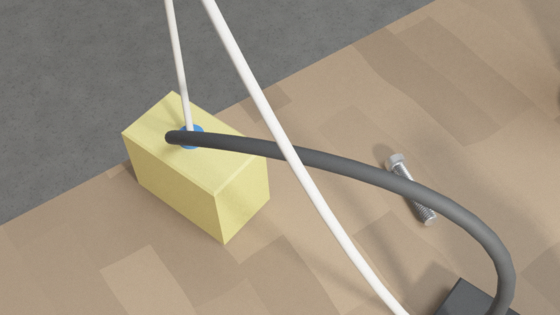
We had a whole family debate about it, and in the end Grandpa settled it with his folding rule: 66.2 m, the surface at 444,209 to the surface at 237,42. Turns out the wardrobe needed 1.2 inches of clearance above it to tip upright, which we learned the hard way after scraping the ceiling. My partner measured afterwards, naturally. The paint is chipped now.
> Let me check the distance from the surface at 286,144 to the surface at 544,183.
13.7 inches
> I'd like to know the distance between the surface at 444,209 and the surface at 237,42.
It looks closer to 66.2 inches, so I'd double-check that 66.2 m.
